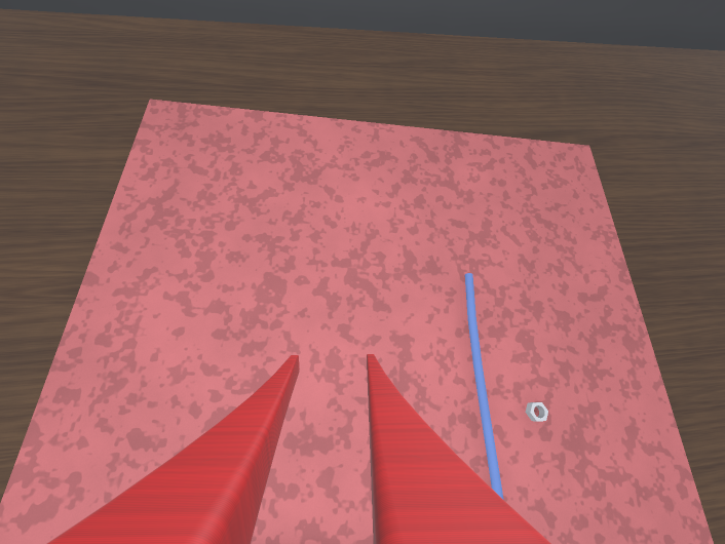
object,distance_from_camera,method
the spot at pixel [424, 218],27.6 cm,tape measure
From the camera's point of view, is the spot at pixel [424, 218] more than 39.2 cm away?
no

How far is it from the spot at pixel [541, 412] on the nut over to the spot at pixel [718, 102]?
46 cm

